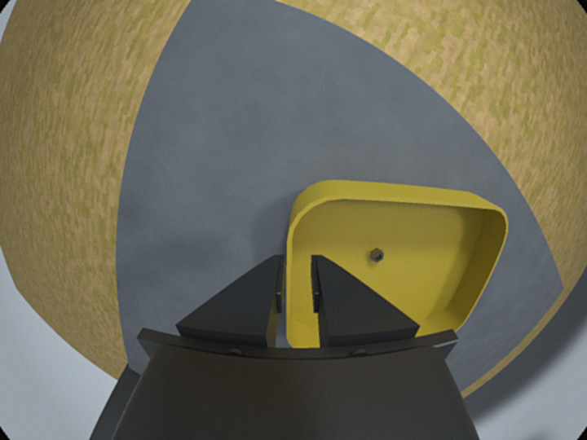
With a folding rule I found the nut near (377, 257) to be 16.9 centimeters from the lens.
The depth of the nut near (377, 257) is 16.9 centimeters.
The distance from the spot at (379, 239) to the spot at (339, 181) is 5.7 centimeters.
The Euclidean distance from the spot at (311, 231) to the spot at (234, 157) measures 7.6 centimeters.
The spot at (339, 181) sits 14.7 centimeters from the camera.
